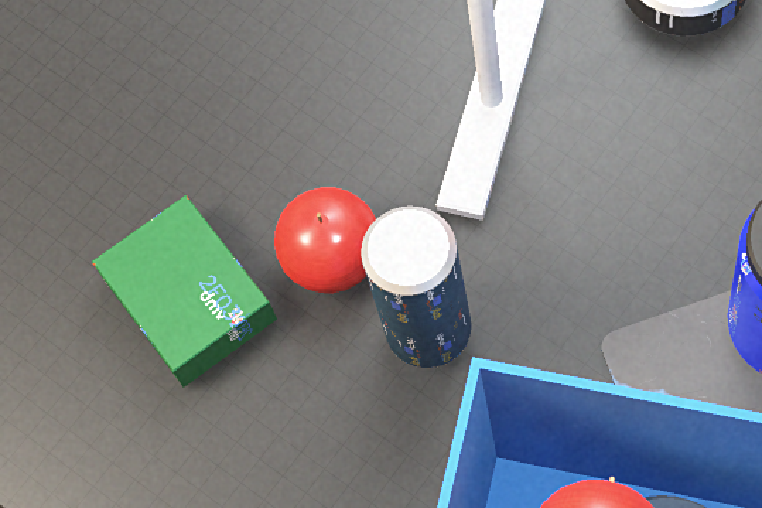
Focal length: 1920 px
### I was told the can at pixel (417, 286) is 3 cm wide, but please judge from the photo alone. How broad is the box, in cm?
7.1 cm

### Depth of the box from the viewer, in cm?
116.5 cm

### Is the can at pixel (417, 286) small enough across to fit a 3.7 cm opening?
No

